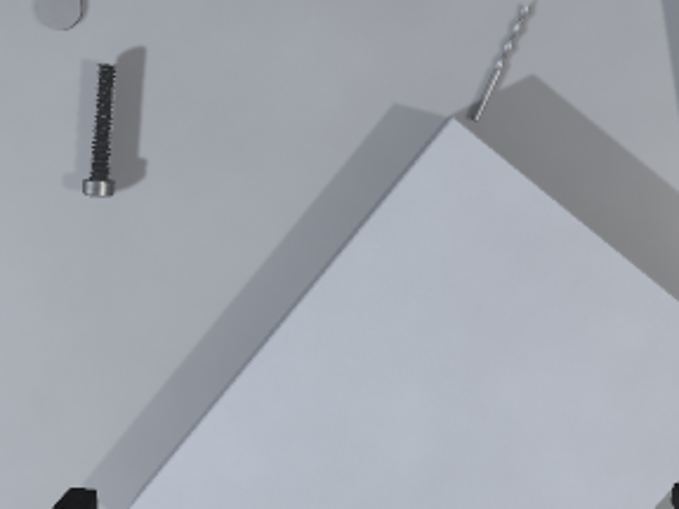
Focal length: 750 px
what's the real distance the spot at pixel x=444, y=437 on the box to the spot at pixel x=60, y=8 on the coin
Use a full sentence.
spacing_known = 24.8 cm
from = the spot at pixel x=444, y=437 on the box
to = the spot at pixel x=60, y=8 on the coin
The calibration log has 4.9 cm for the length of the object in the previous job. Measured point to point, the spot at pixel x=444, y=437 on the box and the spot at pixel x=60, y=8 on the coin are 24.8 cm apart.
